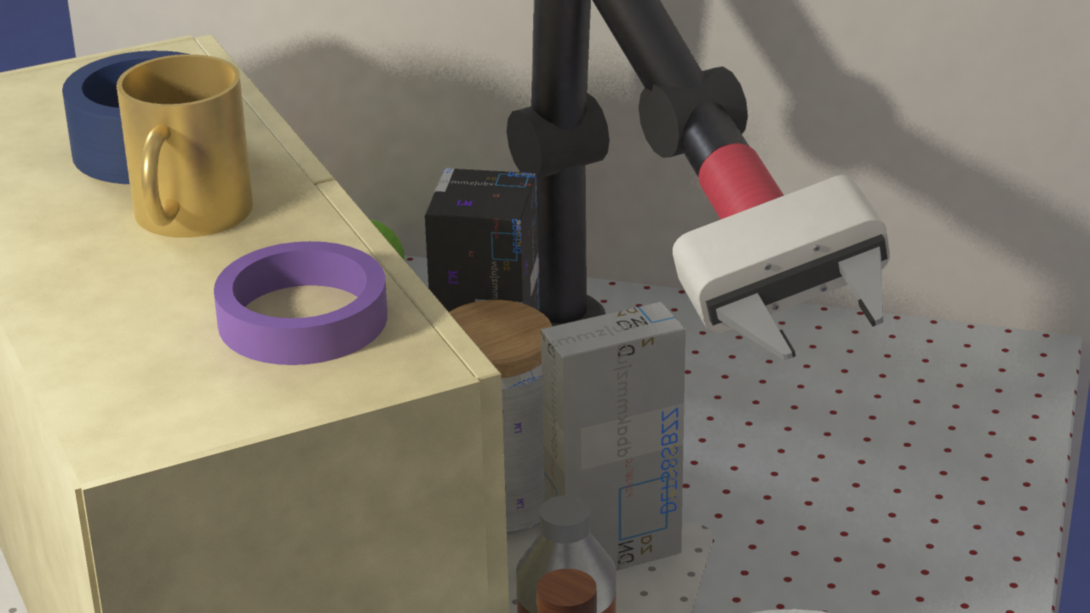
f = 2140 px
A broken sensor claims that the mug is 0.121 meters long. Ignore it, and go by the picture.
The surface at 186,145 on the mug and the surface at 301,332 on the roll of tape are 0.172 meters apart.
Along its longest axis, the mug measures 0.115 meters.
